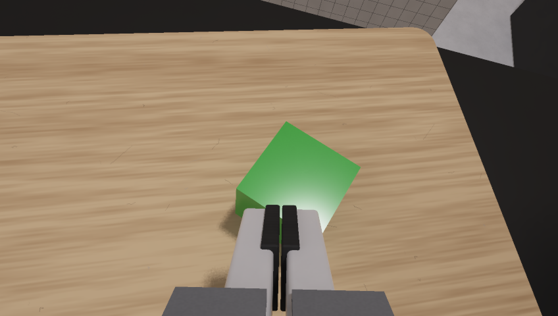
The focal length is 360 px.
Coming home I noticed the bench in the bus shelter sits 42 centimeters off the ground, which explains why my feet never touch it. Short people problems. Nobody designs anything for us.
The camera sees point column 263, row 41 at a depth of 28 centimeters.
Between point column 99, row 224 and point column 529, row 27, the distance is 146 centimeters.
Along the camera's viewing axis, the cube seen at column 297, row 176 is 19 centimeters out.
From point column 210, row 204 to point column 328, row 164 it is 8 centimeters.
